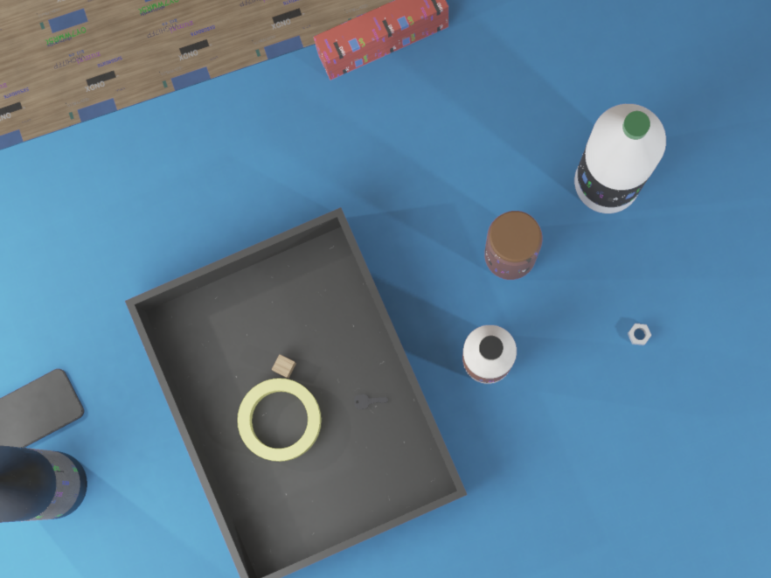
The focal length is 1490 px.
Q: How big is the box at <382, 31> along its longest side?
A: 0.6 feet.
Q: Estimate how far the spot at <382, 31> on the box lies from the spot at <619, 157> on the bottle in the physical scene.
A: 1.3 feet.
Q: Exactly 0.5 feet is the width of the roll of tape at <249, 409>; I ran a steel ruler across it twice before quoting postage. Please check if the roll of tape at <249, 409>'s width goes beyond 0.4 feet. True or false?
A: True.
